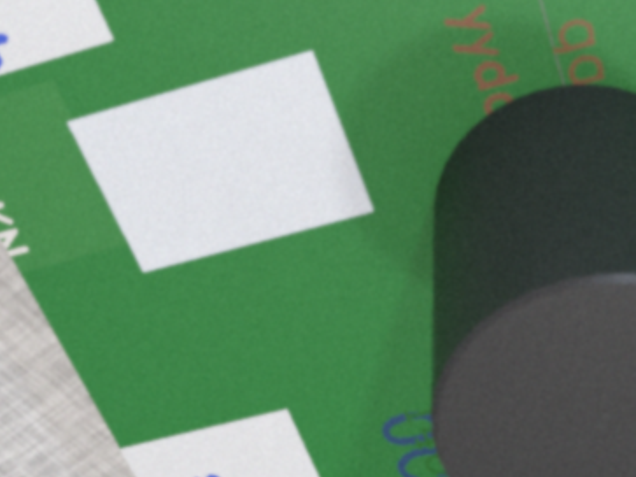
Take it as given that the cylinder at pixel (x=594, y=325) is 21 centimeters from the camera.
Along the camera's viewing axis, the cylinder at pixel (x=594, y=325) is 21 centimeters out.
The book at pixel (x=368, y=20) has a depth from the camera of 26.1 centimeters.
